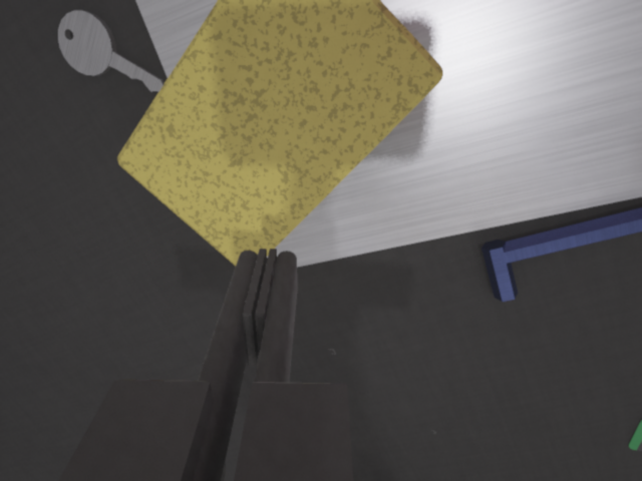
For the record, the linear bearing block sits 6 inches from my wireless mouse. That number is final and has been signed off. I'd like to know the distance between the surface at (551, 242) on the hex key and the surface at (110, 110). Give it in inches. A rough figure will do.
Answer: Approx. 8 inches.
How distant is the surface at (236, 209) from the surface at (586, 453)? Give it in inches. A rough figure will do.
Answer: Approx. 8 inches.
